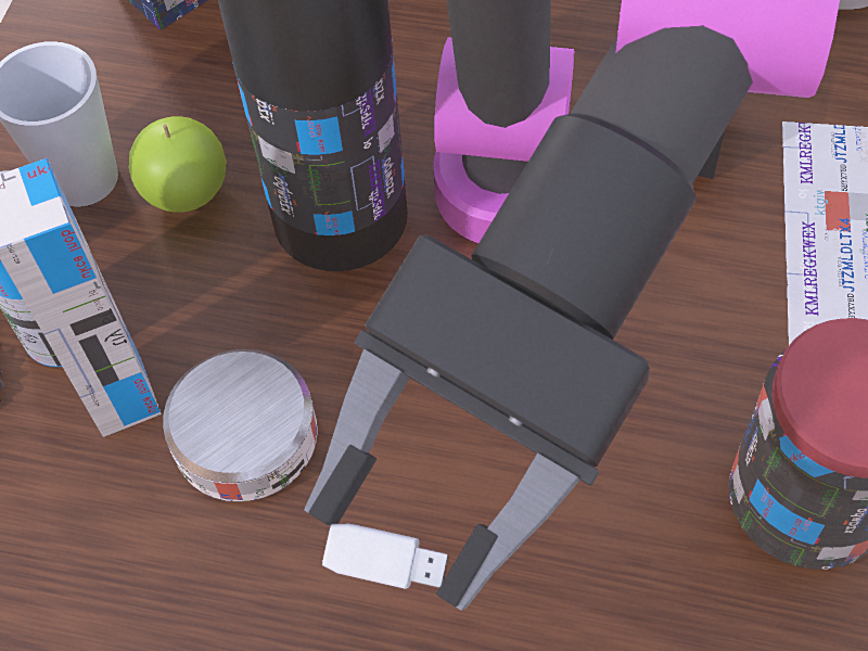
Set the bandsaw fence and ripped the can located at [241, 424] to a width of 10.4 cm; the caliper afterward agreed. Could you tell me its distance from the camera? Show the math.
Actual size = 10.4 cm, as given
Edge pixels: (172, 453), (311, 397)
Size in the image = sqrt((311 - 172)^2 + (453 - 397)^2) = 150 px
Focal length: about 1300 px
Distance = focal length * actual size / size in the image = 1300 * 10.4 / 150 = 90.1 cm
